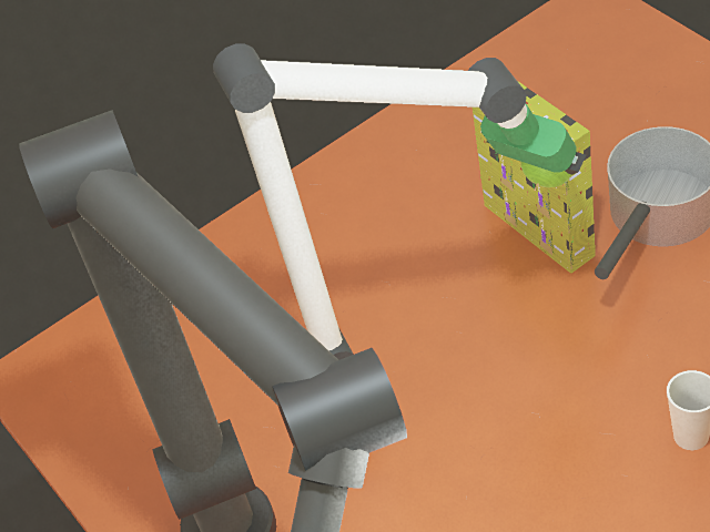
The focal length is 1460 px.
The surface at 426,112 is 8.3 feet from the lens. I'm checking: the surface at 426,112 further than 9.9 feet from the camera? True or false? False
